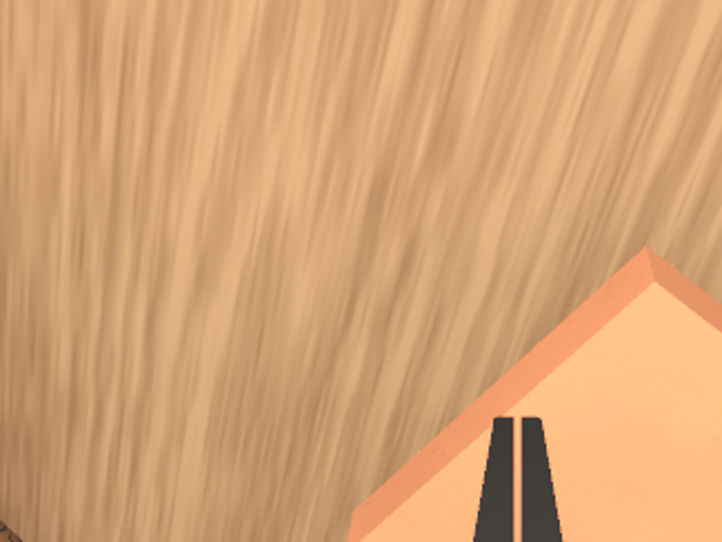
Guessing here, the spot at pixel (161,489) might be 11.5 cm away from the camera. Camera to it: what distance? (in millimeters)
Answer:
181
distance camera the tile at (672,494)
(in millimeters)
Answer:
152
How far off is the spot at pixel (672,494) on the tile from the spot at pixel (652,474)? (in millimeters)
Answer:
6
